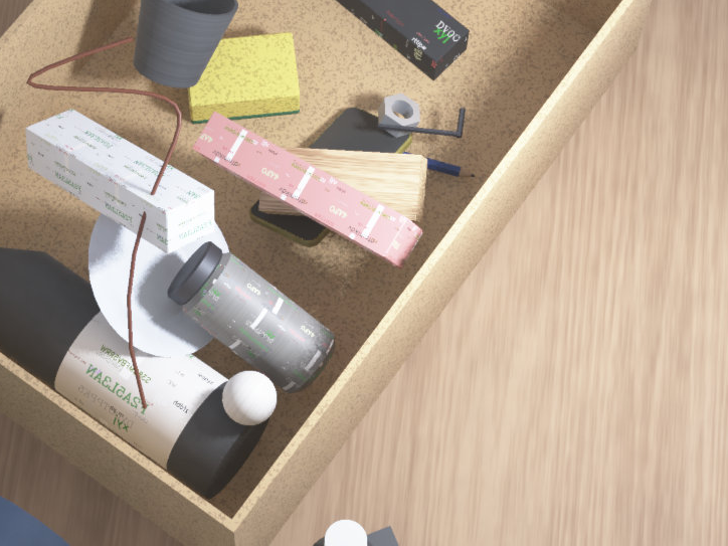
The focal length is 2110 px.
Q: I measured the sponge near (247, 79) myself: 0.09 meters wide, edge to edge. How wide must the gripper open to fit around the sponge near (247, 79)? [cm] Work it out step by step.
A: True span = 9.0 cm, as given
Answer: 9.0 cm
